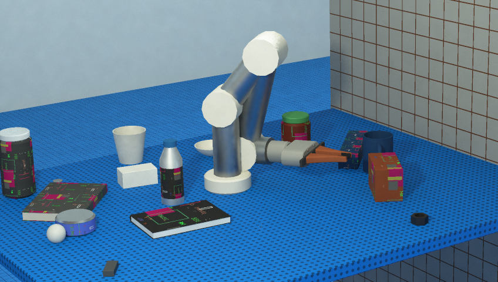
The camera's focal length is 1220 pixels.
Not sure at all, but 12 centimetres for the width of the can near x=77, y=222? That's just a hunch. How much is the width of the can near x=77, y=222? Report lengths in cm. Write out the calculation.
Distance ≈ 256.0 cm
Endpoints: (60, 224), (95, 220)
Apparent span = √((95 − 60)² + (224 − 220)²) = 35 px
Physical span = distance × apparent span / focal length = 256.0 × 35 / 1220 = 7.3 cm
